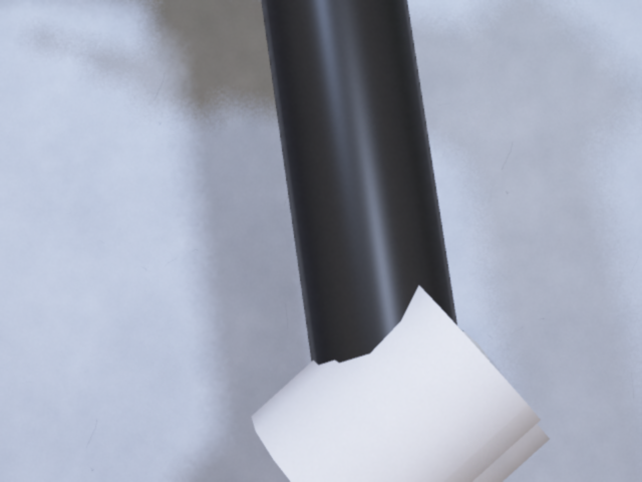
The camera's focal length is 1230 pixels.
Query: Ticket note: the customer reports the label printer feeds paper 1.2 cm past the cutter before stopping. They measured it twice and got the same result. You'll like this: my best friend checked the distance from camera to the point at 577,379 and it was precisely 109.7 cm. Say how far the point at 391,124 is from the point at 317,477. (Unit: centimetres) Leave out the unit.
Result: 18.3
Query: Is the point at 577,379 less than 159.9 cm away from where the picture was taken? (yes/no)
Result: yes
